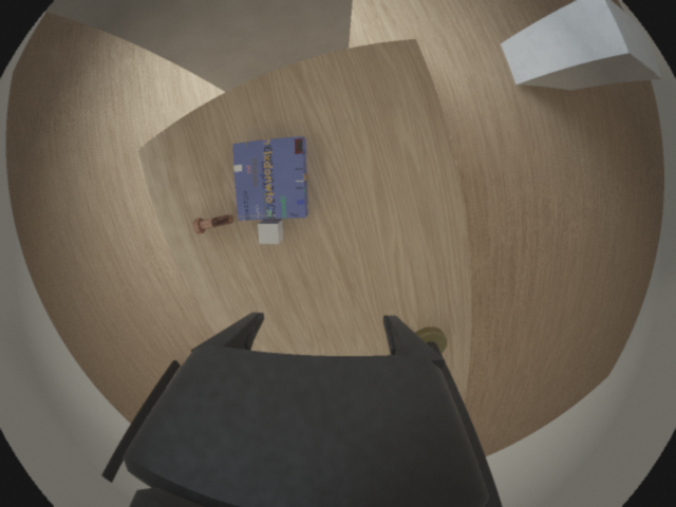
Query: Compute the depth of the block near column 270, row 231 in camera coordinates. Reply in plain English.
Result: The distance from the camera to the block near column 270, row 231 is 0.345m.
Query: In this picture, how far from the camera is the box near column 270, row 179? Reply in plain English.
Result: Along the camera's viewing axis, the box near column 270, row 179 is 0.319m out.
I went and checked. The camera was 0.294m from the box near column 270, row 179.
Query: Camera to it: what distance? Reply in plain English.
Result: The box near column 270, row 179 is at a depth of 0.294m.
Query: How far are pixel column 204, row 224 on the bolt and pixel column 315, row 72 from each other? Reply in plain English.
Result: The vector from pixel column 204, row 224 on the bolt to pixel column 315, row 72 has a length of 0.281m.
